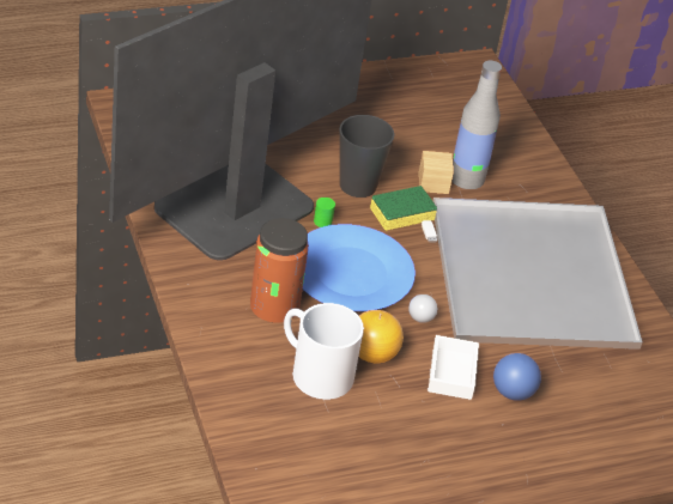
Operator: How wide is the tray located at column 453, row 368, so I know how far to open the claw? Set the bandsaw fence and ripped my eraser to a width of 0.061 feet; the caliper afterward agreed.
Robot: around 0.2 feet
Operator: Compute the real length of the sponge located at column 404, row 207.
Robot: around 0.3 feet
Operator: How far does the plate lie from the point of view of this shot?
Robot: around 8 feet
